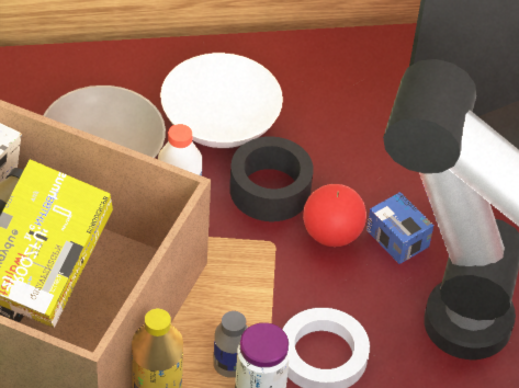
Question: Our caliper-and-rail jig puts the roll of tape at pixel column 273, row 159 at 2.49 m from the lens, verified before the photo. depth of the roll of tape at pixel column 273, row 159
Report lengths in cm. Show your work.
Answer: Depth ≈ 249.0 cm, as given
Answer: 249.0 cm
